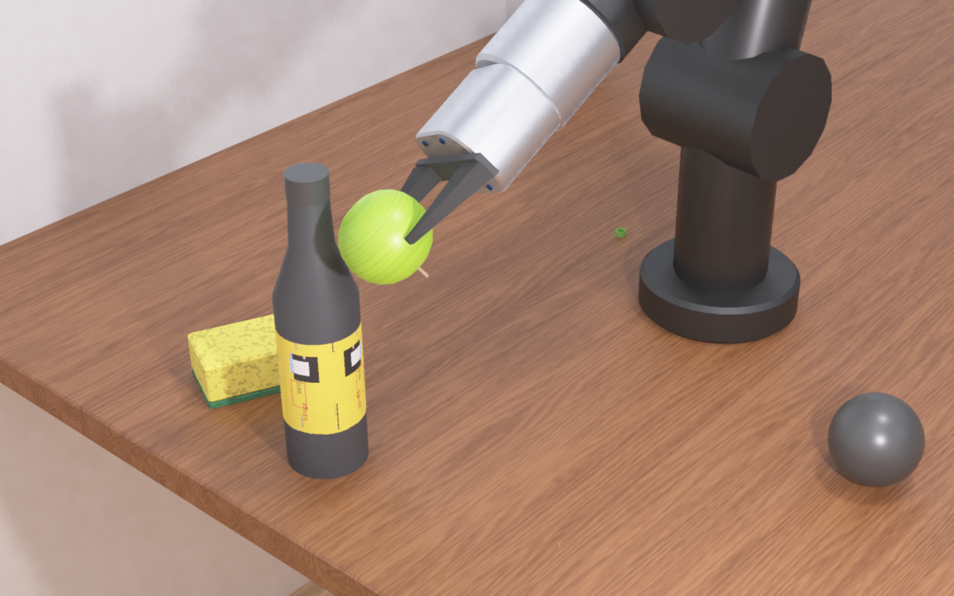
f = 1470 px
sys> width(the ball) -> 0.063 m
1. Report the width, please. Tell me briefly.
According to the information above, 0.063 m.
